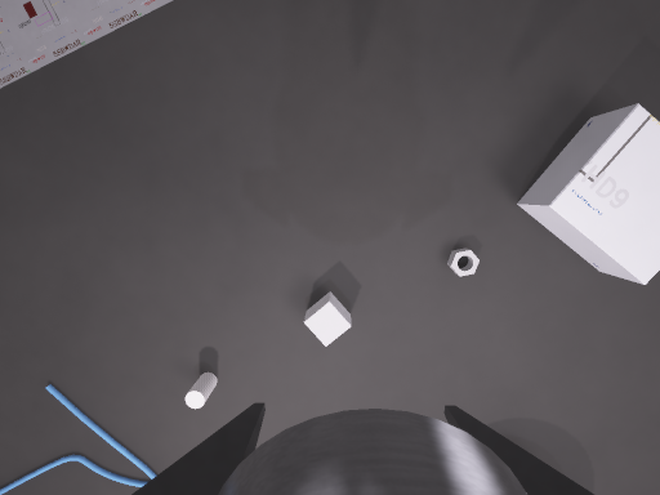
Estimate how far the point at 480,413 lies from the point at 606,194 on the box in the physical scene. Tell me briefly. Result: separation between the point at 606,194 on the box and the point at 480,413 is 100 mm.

From what you told me, 100 mm.

